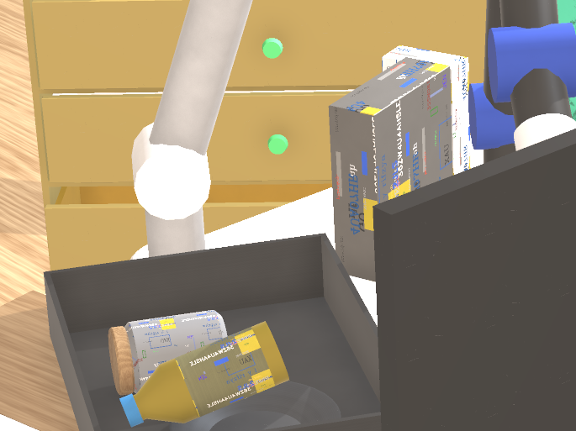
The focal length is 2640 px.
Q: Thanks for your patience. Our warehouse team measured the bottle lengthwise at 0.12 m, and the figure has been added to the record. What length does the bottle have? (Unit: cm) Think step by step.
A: Real size = 12.0 cm (as stated)
No estimate is needed, so the answer is 12.0 cm.
